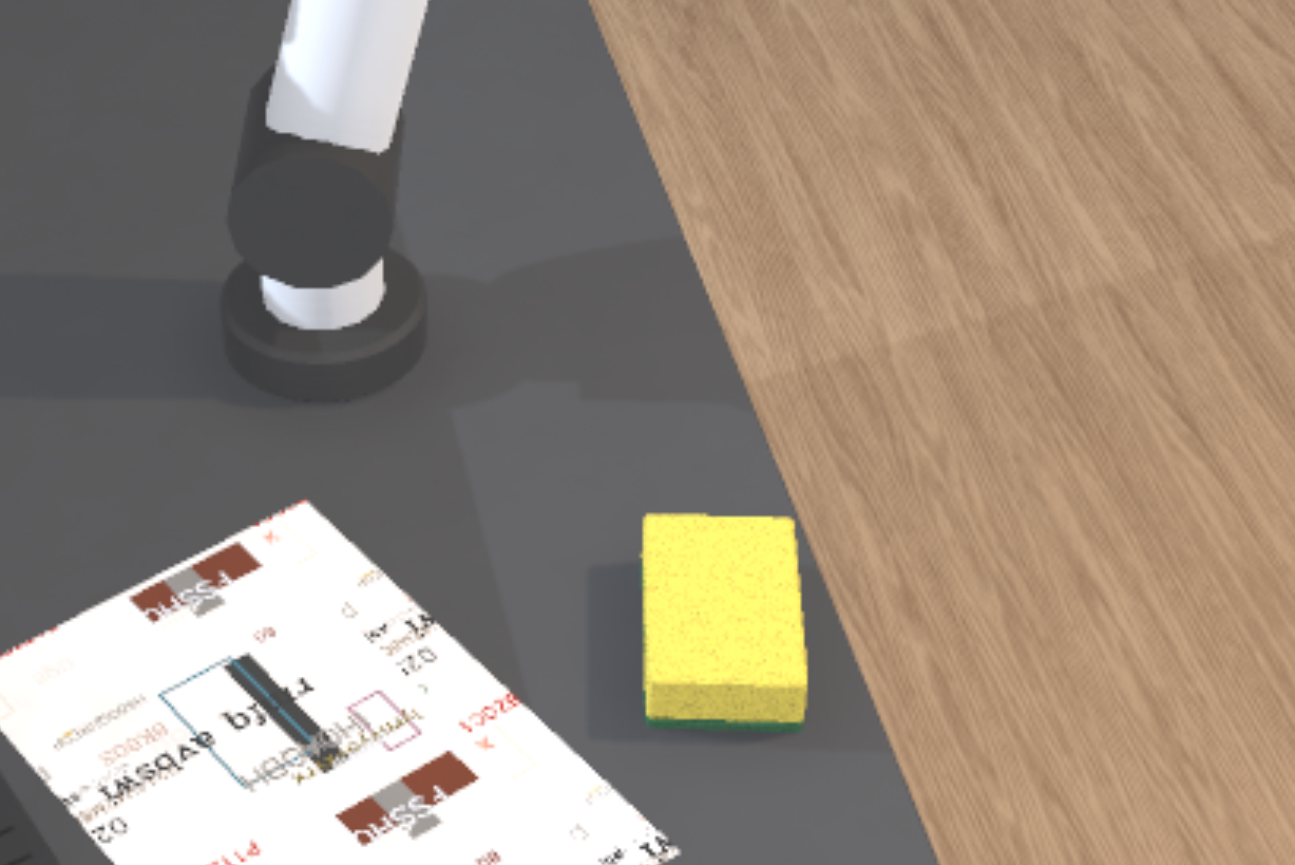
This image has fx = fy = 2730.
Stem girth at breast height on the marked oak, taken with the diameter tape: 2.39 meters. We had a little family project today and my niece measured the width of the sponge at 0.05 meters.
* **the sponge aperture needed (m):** 0.05
